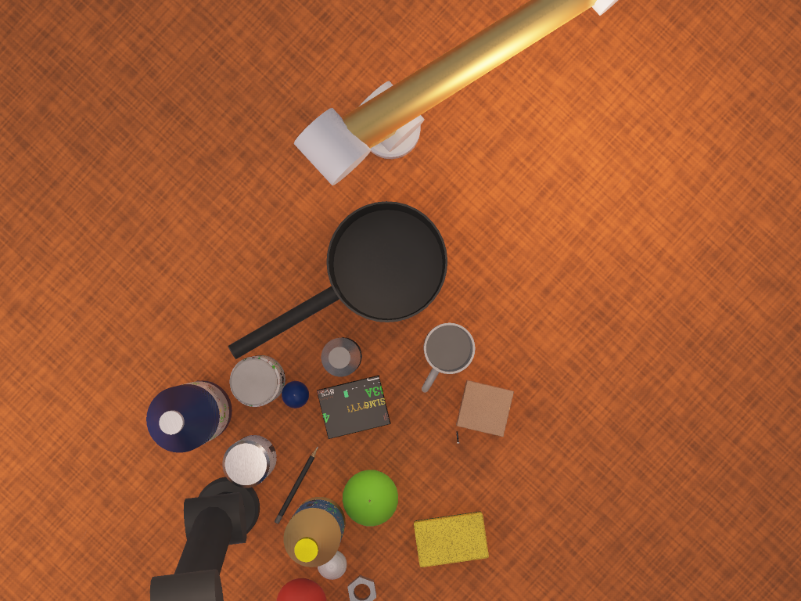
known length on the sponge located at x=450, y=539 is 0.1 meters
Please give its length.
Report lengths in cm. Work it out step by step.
Physical size = 10.0 cm (given)
There's nothing to calculate: the length is 10.0 cm.
